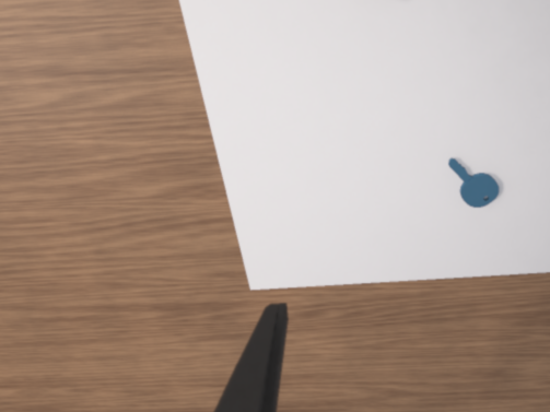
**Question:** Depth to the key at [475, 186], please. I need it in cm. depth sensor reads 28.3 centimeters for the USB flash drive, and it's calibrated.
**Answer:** about 31.2 centimeters

